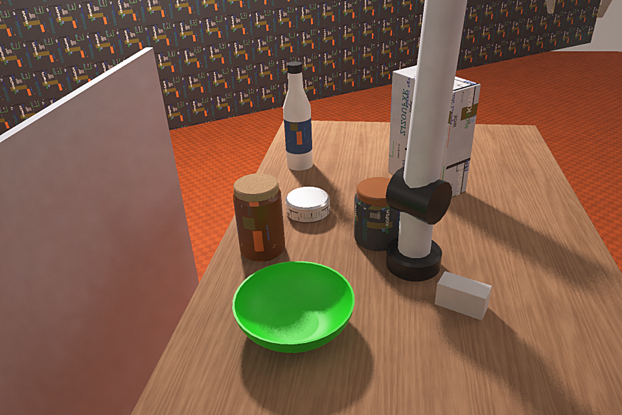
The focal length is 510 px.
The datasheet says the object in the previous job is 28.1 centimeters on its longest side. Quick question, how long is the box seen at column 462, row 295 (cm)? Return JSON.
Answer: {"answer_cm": 7.2}
